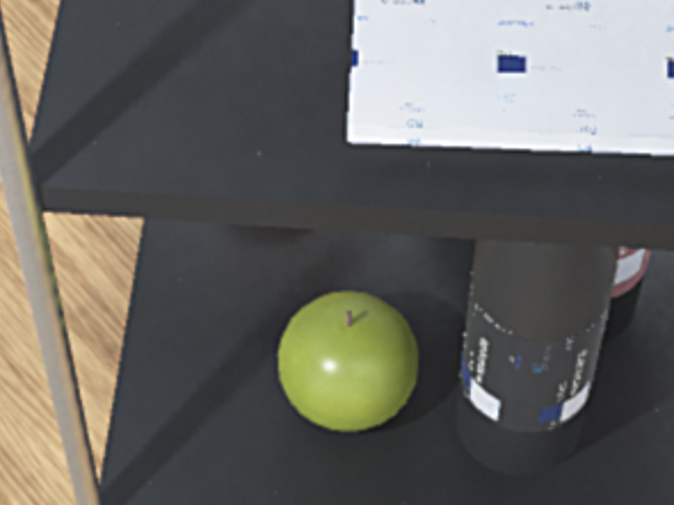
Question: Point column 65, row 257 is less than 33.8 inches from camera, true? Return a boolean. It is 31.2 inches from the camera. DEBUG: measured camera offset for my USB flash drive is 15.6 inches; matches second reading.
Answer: True.

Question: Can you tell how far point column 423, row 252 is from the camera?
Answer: That's 30.7 inches.

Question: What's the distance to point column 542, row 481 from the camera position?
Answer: The depth is 28.1 inches.

